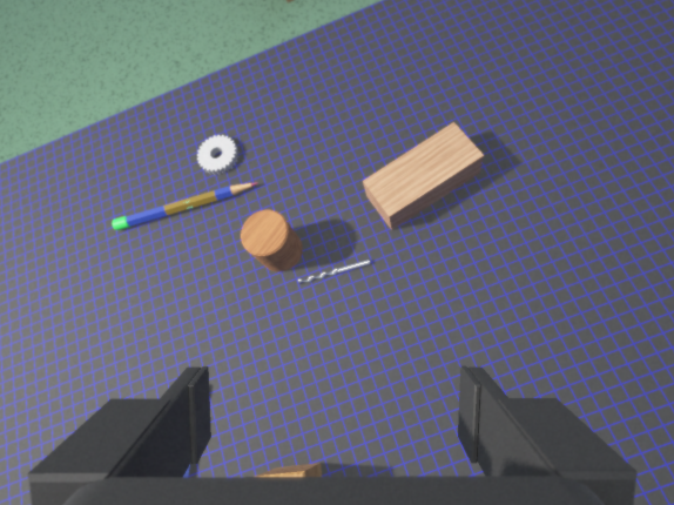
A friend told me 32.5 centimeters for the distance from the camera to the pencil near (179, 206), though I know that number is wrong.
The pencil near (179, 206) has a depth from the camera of 40.9 centimeters.
